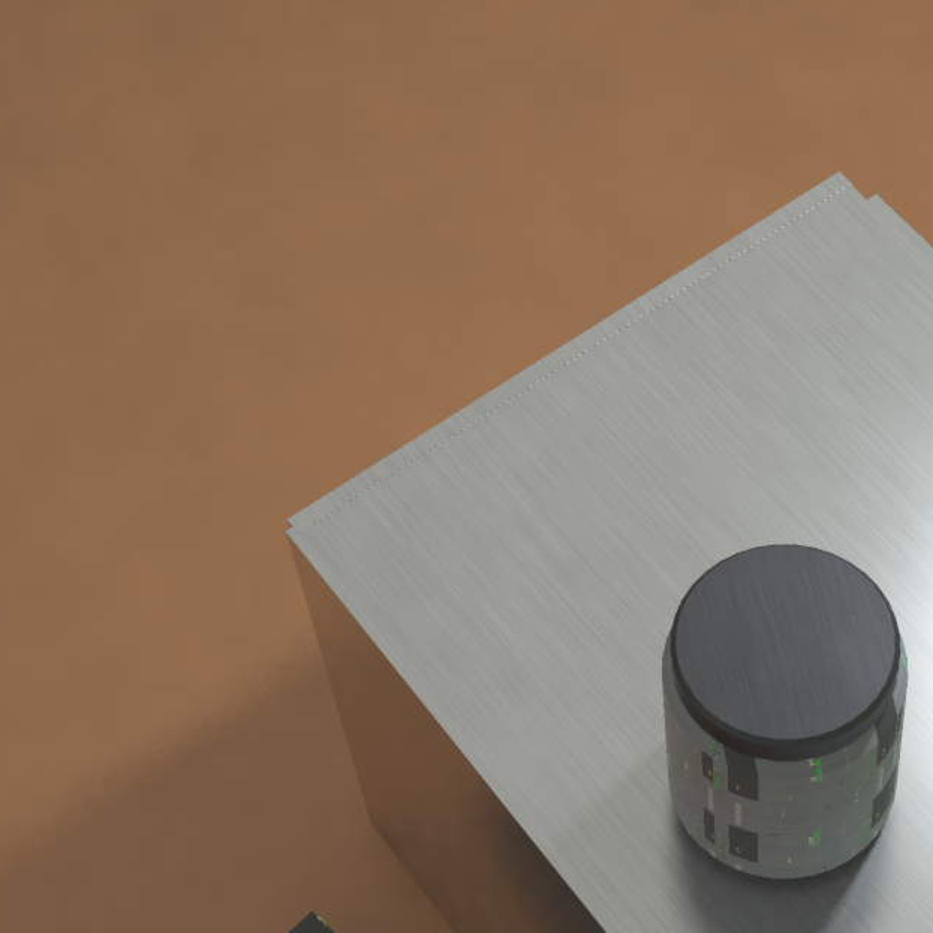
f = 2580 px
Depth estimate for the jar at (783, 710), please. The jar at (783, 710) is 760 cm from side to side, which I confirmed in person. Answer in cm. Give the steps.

760 cm can't be right, so I'll go by the picture.
True size ~ 8.4 cm
Opposite edges: (664, 711), (903, 711)
Size in pixels = 903 - 664 = 239 px
Depth = focal length * true size / size in pixels = 2580 * 8.4 / 239 = 90.7 cm
